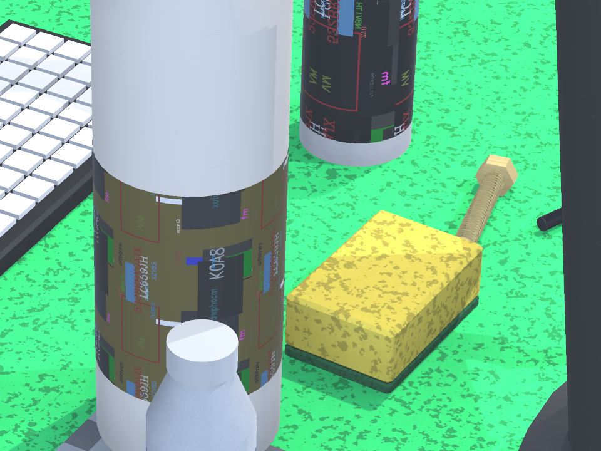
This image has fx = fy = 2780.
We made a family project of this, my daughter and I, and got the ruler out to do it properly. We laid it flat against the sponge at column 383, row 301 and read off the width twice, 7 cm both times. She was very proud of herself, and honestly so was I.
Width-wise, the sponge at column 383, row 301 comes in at 7 cm.
